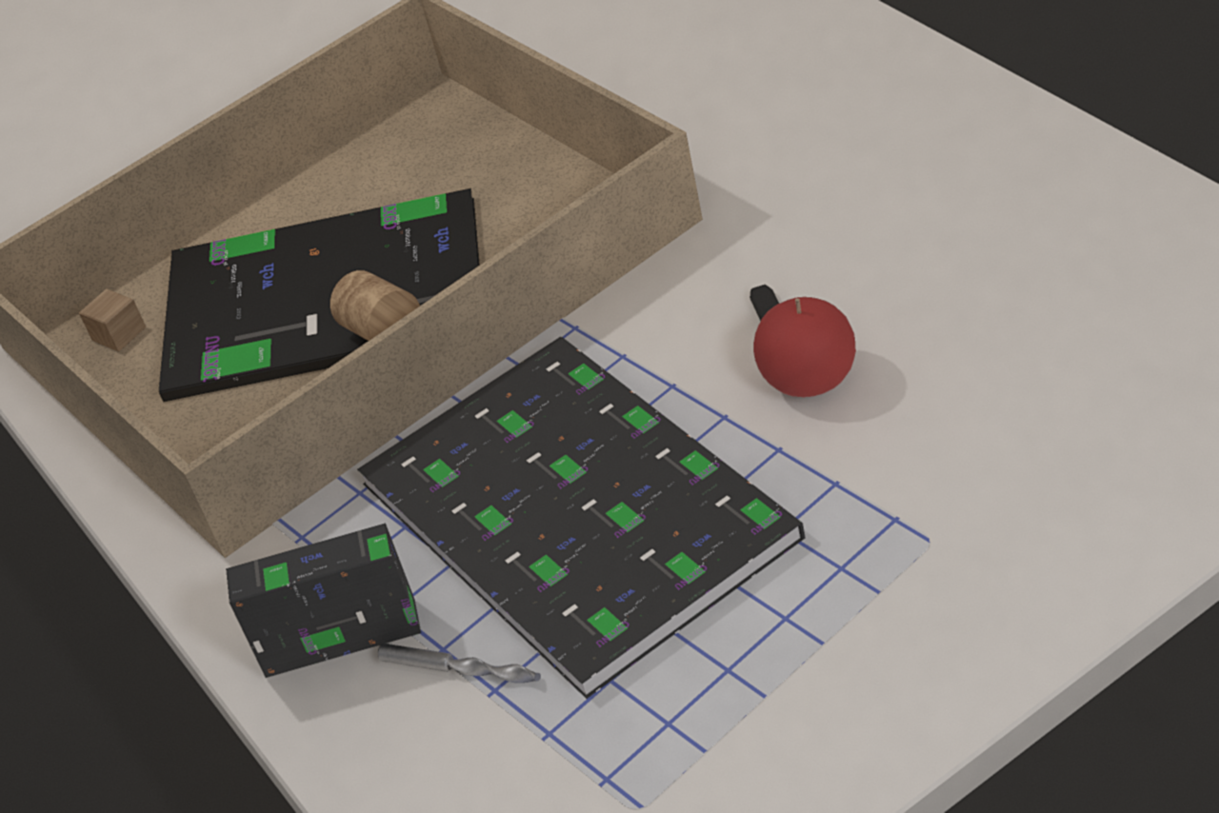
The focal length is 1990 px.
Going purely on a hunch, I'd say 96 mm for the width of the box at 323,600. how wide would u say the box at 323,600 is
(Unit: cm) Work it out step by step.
Distance from the camera ≈ 110.8 cm
Edges: (240, 624), (406, 577)
Span in pixels = √((406 − 240)² + (624 − 577)²) = 173 px
True span = distance from the camera × span in pixels ÷ focal length = 110.8 × 173 ÷ 1990 = 9.6 cm
